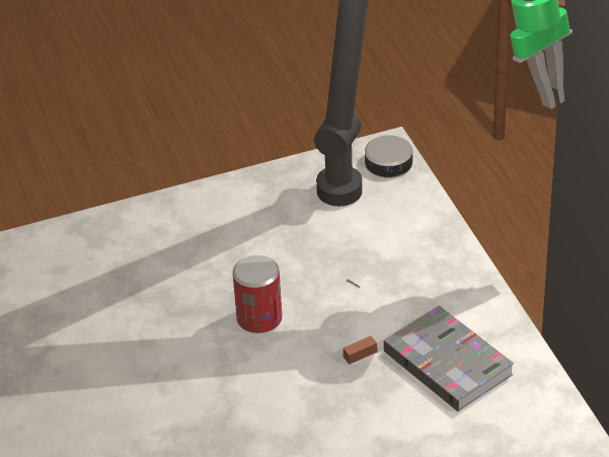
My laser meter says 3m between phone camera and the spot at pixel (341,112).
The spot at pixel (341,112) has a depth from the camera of 3m.
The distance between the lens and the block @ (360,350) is 2.8m.
